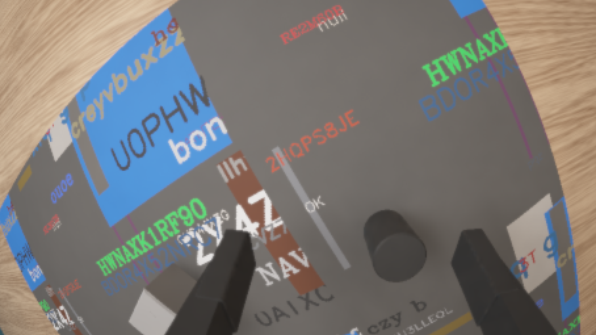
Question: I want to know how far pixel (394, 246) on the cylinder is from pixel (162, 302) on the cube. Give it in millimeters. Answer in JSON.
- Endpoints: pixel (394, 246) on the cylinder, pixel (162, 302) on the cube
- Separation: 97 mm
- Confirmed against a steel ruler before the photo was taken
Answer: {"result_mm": 97}

